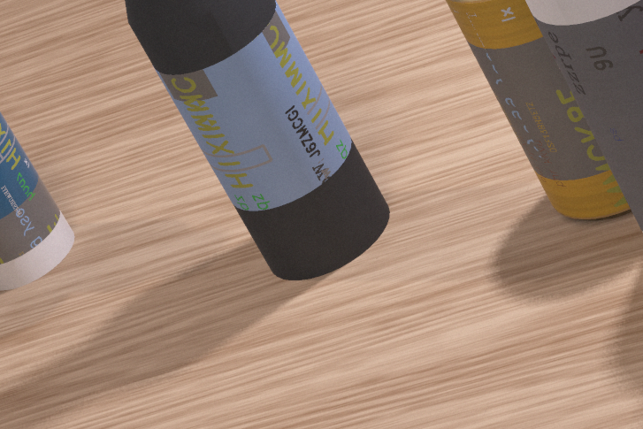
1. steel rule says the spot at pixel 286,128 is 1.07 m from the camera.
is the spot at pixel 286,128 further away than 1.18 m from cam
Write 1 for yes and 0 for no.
0
